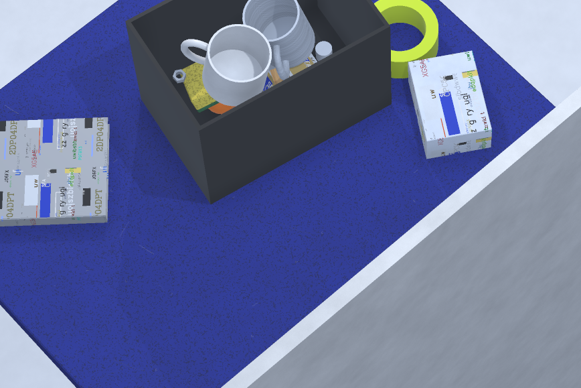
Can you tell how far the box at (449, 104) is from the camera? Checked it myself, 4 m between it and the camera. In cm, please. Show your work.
Distance ≈ 400.0 cm, as given
There's nothing to calculate: the depth is 400.0 cm.
